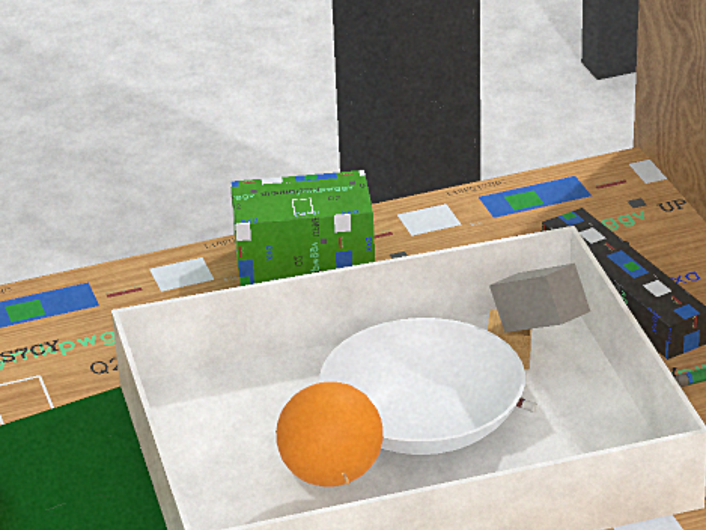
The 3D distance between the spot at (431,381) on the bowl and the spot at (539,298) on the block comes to 0.12 m.
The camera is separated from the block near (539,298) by 1.84 m.
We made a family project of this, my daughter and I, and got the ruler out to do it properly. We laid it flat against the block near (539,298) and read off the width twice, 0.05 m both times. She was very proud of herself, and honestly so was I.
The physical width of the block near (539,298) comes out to 0.05 m.
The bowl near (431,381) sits 2.03 m from the camera.
